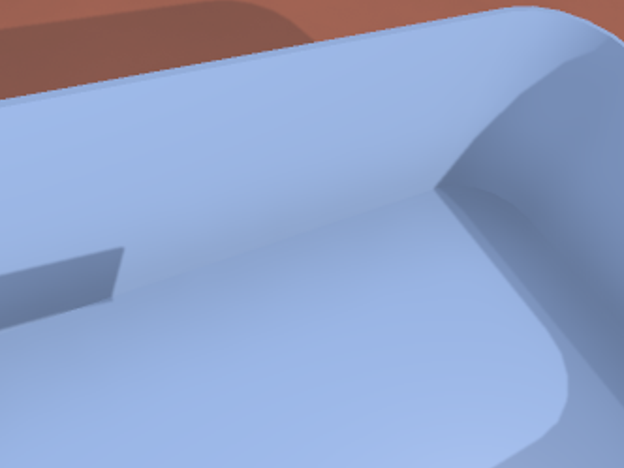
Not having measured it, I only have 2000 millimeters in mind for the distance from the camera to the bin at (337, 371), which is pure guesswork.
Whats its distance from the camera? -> about 209 millimeters
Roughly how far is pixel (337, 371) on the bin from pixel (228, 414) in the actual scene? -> about 35 millimeters
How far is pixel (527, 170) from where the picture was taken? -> about 254 millimeters
